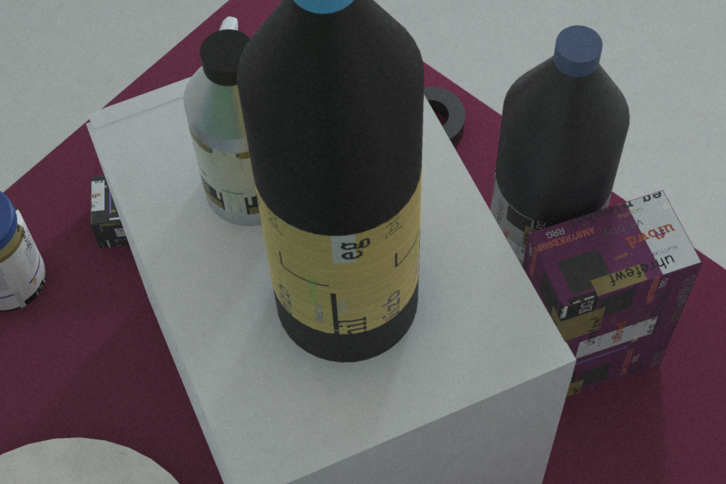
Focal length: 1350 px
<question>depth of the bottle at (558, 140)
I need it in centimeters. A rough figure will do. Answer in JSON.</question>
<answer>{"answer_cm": 90}</answer>
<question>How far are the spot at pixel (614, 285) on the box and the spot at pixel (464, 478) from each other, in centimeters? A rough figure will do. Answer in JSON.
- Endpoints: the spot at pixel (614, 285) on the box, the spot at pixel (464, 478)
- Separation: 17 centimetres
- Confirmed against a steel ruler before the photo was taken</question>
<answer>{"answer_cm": 17}</answer>
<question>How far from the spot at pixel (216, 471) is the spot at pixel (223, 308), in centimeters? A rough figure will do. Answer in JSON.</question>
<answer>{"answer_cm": 27}</answer>
